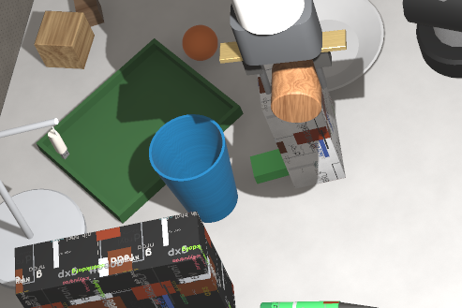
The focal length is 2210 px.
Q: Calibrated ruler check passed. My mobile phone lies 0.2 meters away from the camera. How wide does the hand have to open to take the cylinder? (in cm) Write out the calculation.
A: Depth ≈ 209.4 cm
Endpoints: (271, 90), (320, 90)
Size in pixels = 320 - 271 = 49 px
Real size = depth × size in pixels / focal length = 209.4 × 49 / 2210 = 4.6 cm
